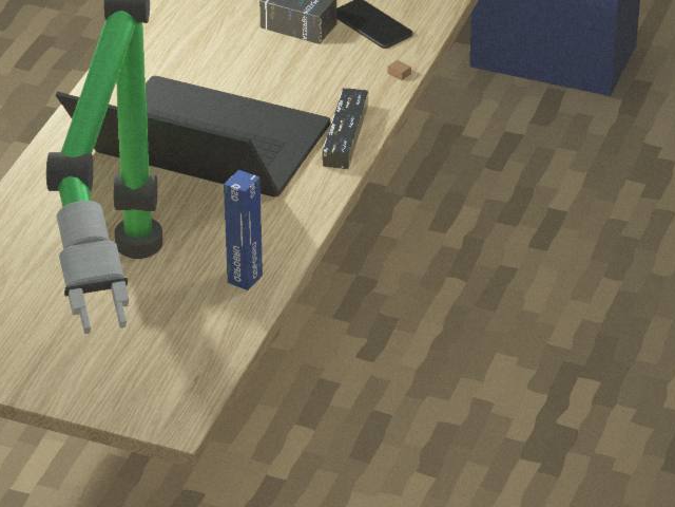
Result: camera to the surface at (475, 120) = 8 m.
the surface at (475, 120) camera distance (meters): 8
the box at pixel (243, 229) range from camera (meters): 5.73
